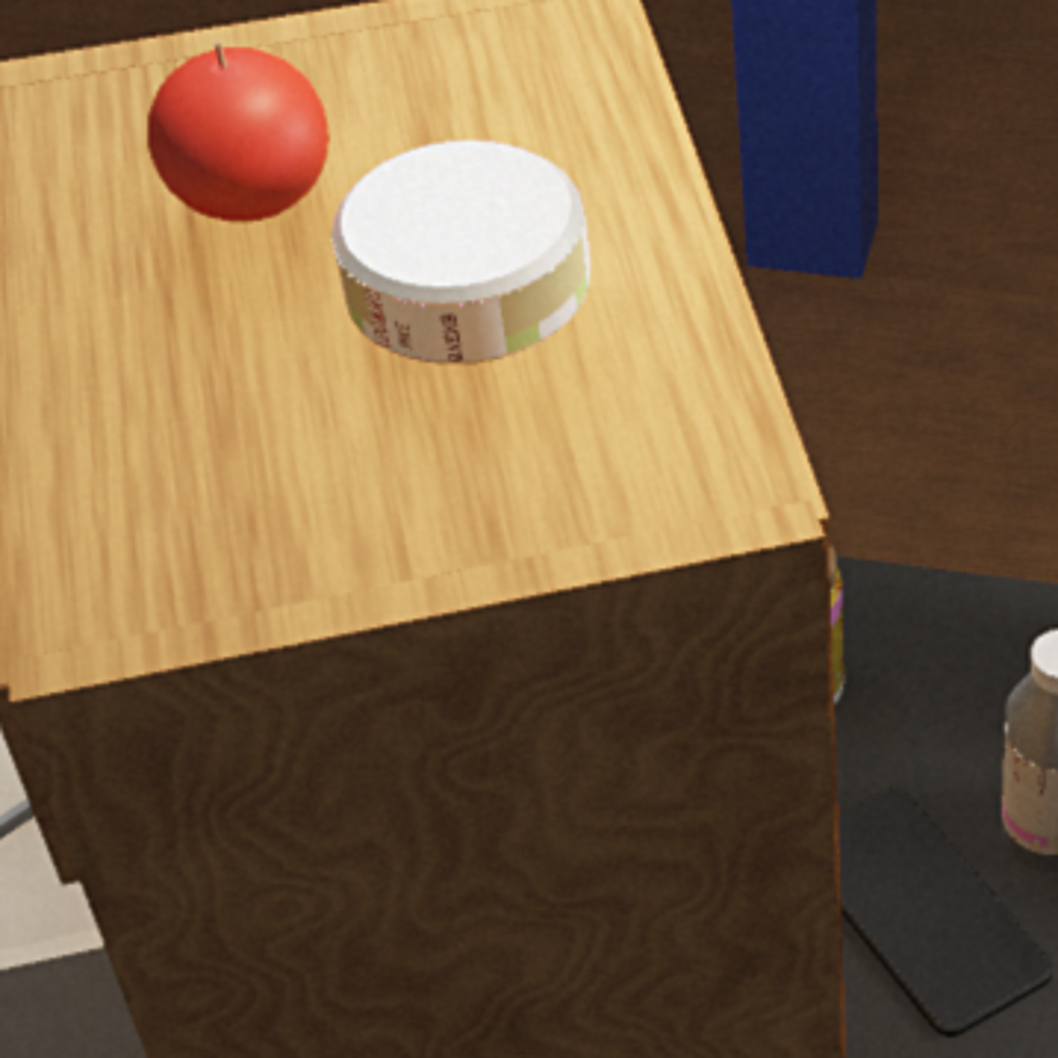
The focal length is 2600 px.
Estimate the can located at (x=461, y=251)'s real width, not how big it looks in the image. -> roughly 82 mm
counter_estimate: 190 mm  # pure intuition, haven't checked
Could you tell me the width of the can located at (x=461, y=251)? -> roughly 82 mm
